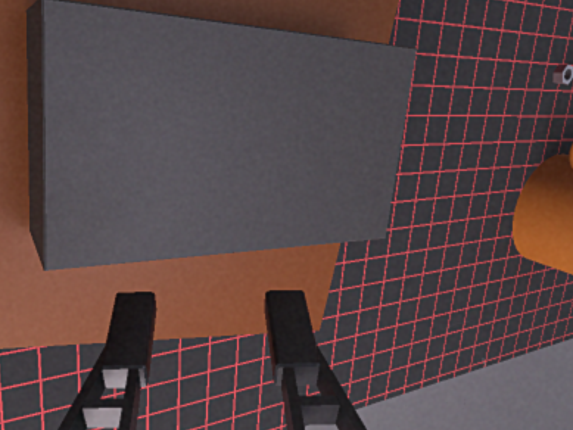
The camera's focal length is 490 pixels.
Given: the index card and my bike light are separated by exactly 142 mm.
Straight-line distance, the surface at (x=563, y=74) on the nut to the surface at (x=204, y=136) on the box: 309 mm.
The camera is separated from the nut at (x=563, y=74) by 385 mm.
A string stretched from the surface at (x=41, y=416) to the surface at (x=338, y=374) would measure 195 mm.
